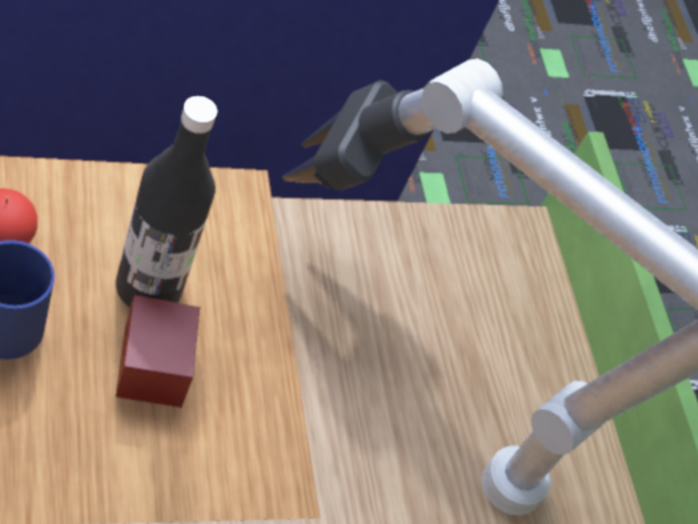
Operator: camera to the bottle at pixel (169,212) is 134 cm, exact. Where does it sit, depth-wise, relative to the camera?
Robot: 134 cm
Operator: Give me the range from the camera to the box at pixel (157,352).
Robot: 138 cm
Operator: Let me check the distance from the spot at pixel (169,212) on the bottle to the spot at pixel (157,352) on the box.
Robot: 15 cm
